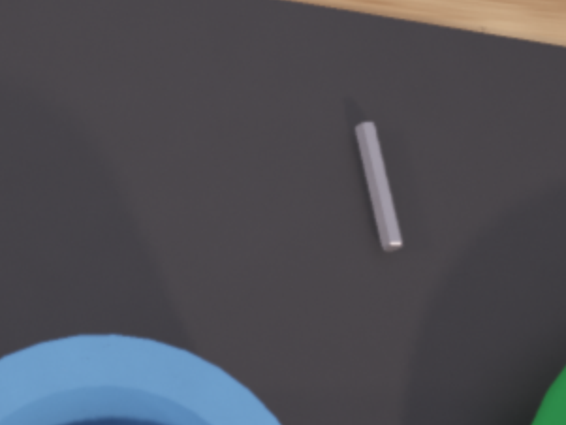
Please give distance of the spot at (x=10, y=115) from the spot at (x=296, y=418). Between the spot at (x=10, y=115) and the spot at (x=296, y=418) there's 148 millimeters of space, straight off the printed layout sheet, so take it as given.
148 millimeters
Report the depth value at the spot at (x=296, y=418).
334 millimeters
